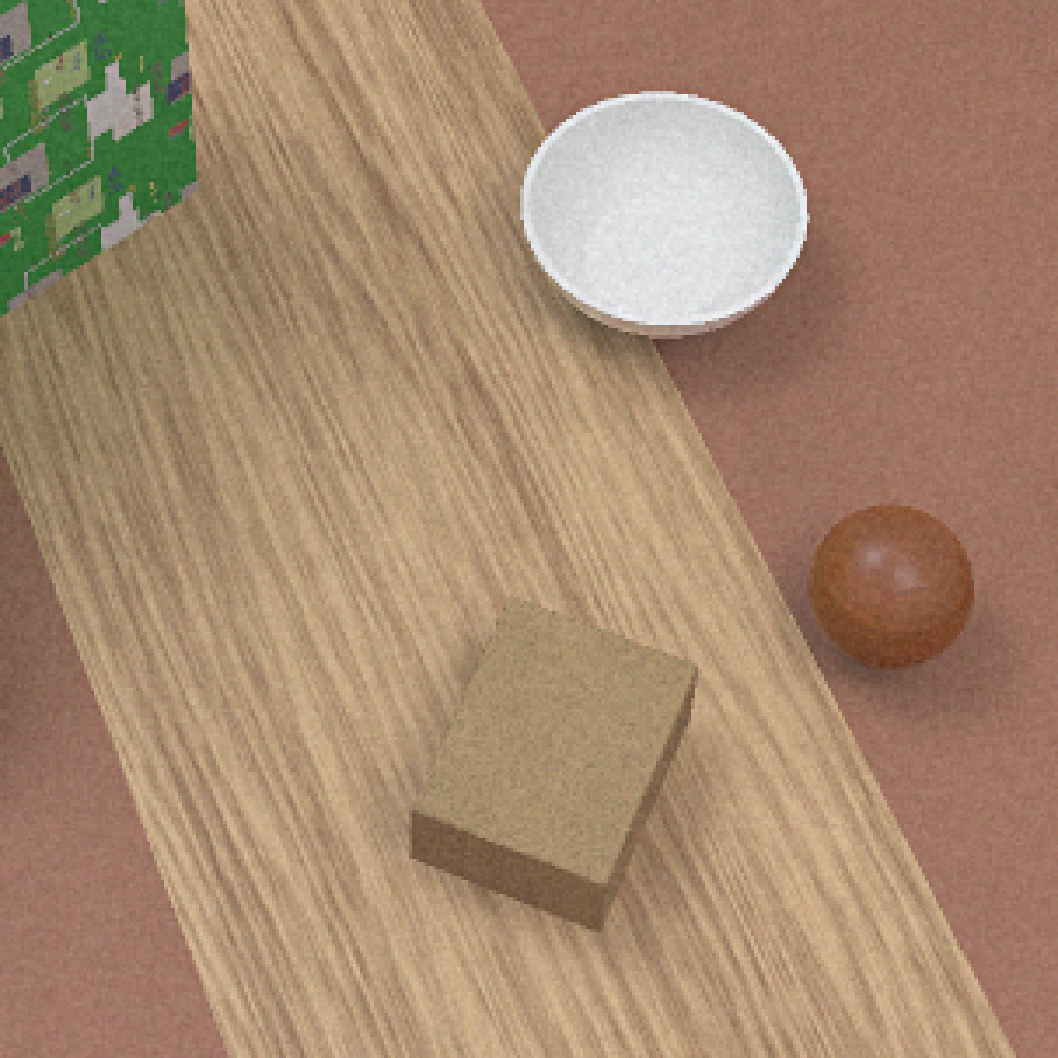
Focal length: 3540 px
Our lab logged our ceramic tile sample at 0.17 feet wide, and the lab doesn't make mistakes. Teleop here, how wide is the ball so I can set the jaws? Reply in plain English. Edge to edge, the ball spans 0.2 feet.
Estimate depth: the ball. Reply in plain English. The range from the camera to the ball is 3.9 feet.
